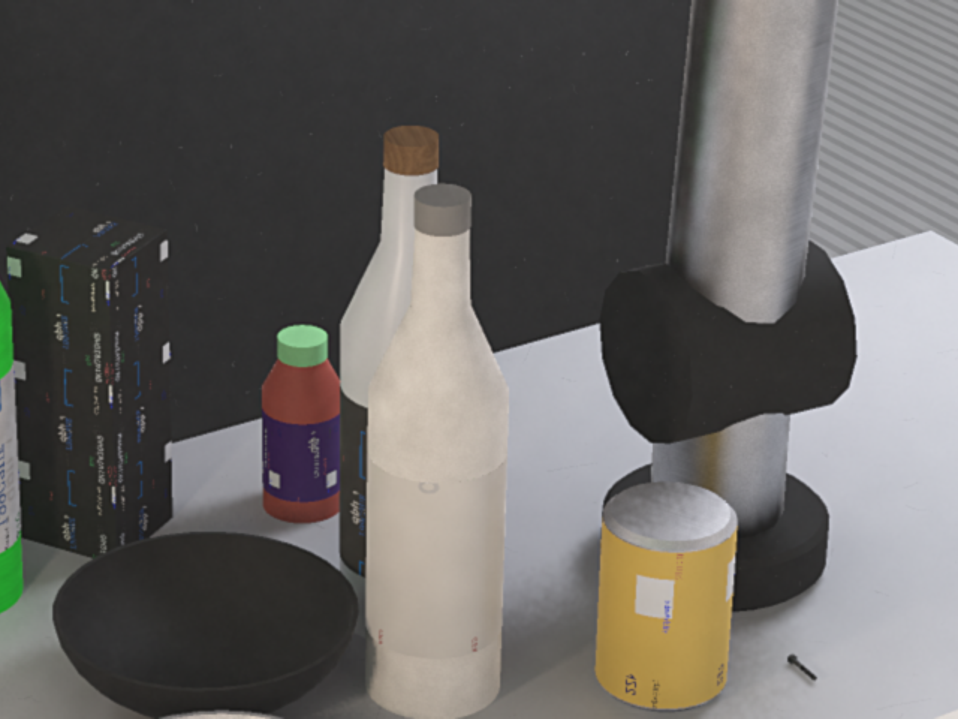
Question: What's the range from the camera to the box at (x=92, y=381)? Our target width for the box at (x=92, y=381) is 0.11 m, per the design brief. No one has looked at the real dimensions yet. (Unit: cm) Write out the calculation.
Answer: Physical size ~ 9.3 cm
Edge pixels: (15, 384), (169, 380)
Size in the image = sqrt((169 - 15)**2 + (384 - 380)**2) = 154 px
Focal length ~ 3300 px
Depth = focal length * physical size / size in the image = 3300 * 9.3 / 154 = 199.3 cm
